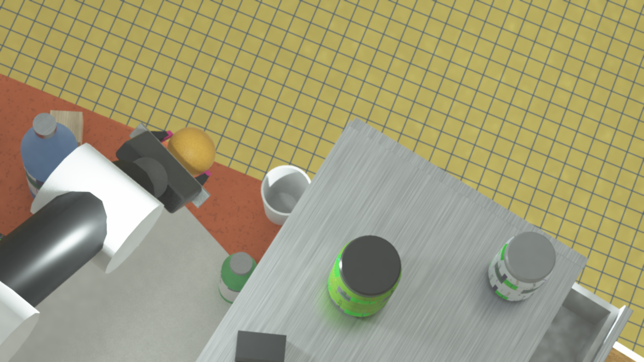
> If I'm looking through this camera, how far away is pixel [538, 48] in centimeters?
381
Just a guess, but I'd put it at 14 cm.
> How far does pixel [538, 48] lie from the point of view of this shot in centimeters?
381
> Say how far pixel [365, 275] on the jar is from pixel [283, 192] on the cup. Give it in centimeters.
68
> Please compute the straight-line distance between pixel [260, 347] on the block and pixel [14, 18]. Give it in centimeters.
174
